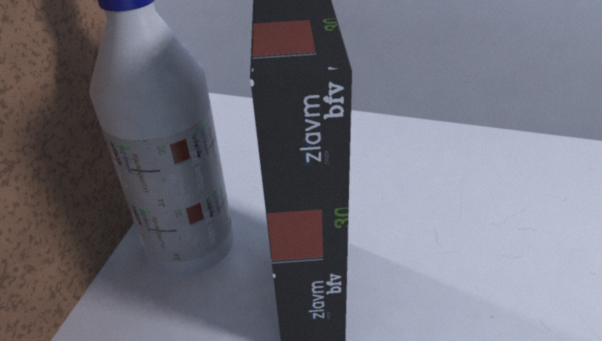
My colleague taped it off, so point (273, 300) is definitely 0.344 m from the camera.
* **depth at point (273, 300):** 0.344 m.
